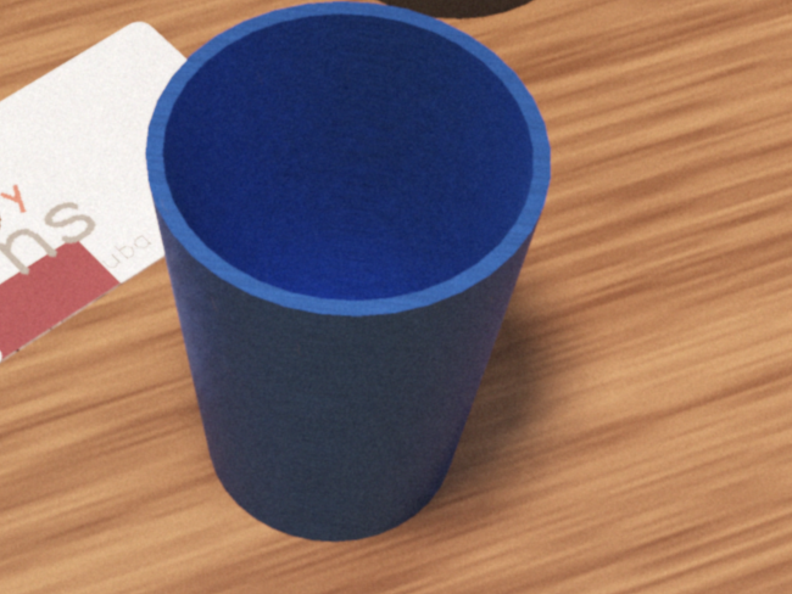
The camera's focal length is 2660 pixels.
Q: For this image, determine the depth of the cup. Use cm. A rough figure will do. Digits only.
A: 50
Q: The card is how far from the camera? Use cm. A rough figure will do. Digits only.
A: 55
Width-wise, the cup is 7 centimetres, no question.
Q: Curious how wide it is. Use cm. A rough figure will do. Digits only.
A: 7
